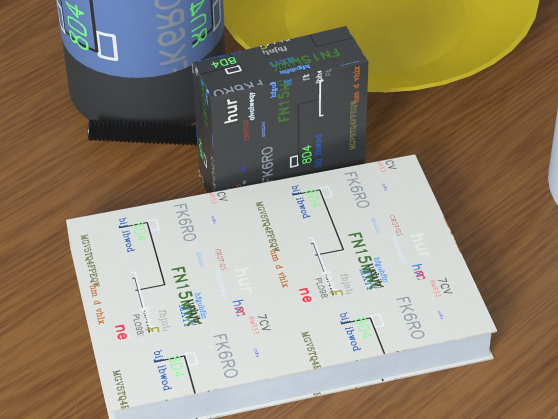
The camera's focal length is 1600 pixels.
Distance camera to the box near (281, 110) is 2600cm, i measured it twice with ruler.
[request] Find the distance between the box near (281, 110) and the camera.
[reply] 2600cm can't be right. It looks like about 78cm.
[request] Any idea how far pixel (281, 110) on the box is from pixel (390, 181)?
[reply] Straight line: 7cm.
